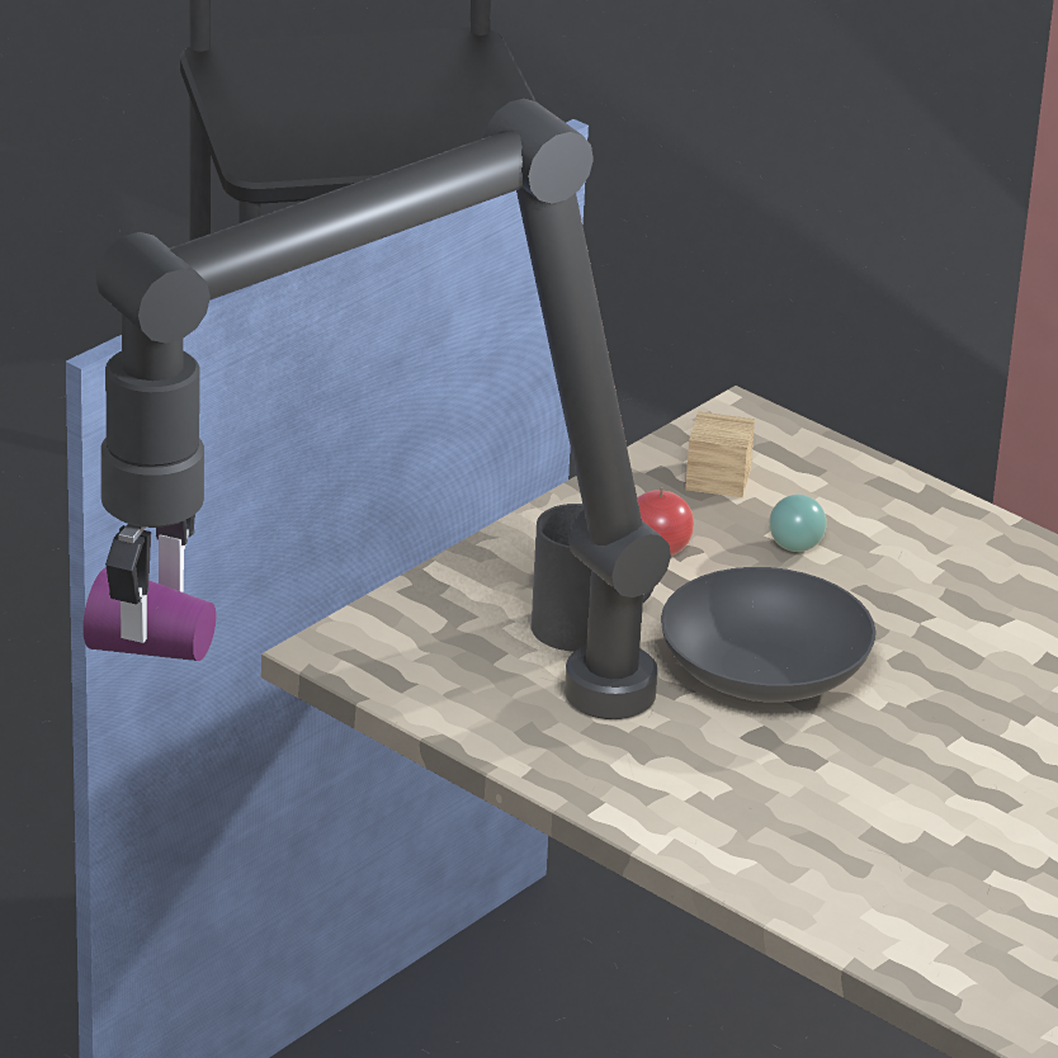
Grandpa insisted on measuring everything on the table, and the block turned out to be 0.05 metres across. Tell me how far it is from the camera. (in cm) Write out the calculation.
Actual span = 5.0 cm (given)
Opposite edges: (689, 450), (752, 458)
Span in the image = sqrt((752 - 689)^2 + (458 - 450)^2) = 64 px
Focal length: about 4150 px
Depth = focal length * actual span / span in the image = 4150 * 5.0 / 64 = 324.2 cm
